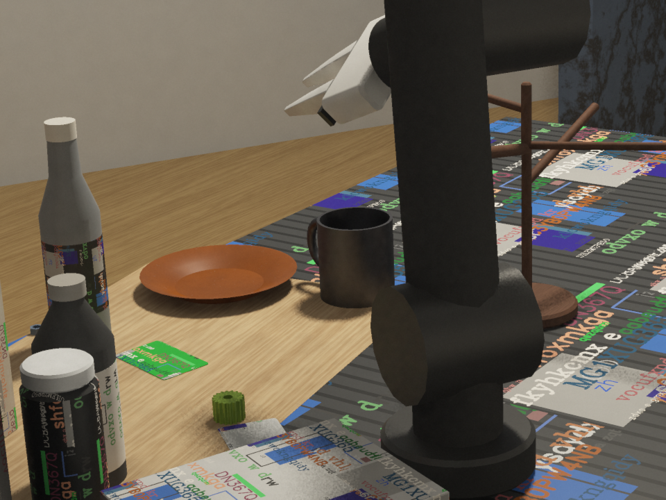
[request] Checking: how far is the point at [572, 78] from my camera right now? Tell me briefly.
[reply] Somewhere near 163.4 inches.
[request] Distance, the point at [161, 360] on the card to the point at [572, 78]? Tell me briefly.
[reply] Straight line: 109.8 inches.
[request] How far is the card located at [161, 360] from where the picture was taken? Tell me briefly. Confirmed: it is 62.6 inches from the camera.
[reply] It's 62.6 inches.
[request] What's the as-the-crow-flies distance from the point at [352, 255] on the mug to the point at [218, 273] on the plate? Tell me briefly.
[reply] Straight line: 8 inches.
